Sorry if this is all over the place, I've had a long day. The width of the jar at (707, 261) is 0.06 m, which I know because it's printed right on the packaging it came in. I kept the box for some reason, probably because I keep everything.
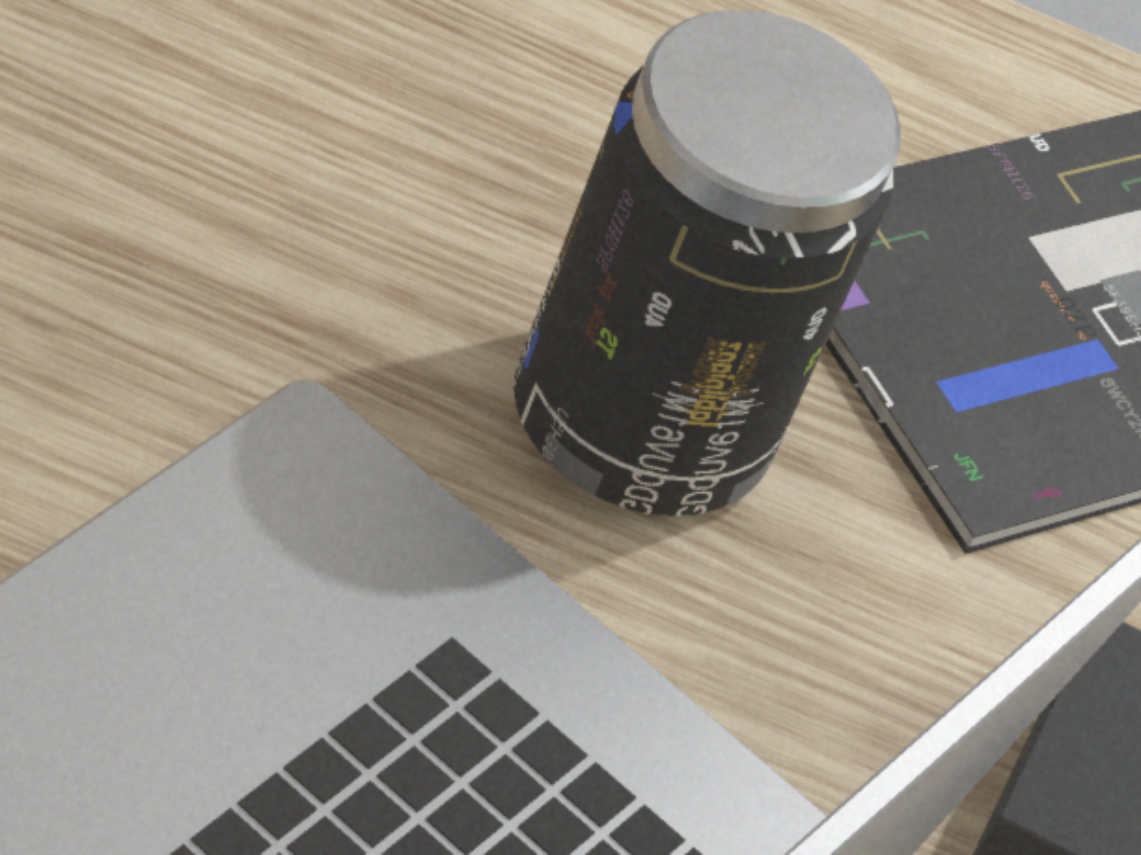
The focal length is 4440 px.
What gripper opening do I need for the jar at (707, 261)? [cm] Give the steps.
Actual span = 6.0 cm, as given
No estimate is needed, so the answer is 6.0 cm.
